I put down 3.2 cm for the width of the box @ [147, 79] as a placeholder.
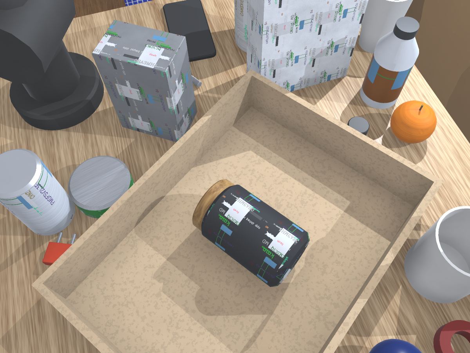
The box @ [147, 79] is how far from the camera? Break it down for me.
True span ~ 13.7 cm
Opposite edges: (98, 69), (194, 92)
Apparent span = sqrt((194 - 98)**2 + (92 - 69)**2) = 99 px
Focal length ~ 430 px
Depth = focal length * true span / apparent span = 430 * 13.7 / 99 = 59.5 cm
